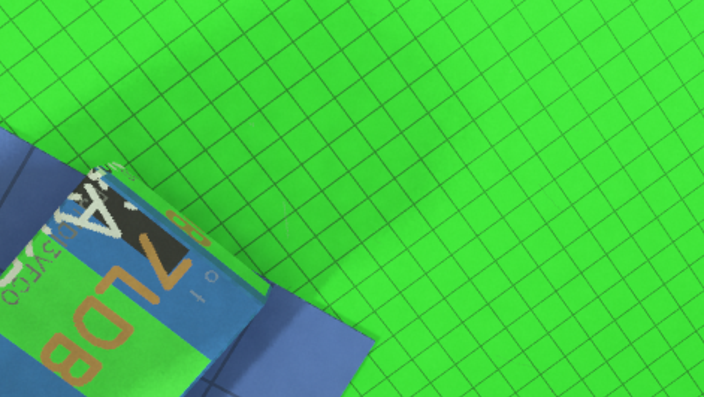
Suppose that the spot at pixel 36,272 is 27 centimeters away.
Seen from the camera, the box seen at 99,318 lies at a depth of 27.2 centimeters.
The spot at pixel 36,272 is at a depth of 27 centimeters.
